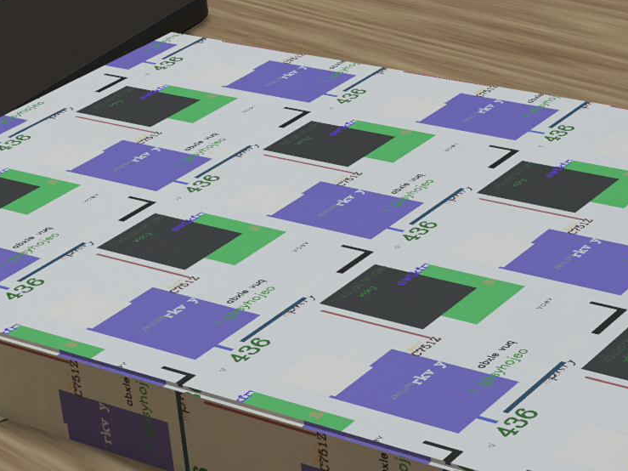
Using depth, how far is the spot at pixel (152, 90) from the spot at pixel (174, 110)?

18 millimeters.

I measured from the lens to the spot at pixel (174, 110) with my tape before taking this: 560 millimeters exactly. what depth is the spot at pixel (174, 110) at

560 millimeters.

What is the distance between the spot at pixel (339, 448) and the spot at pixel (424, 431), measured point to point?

17 millimeters.

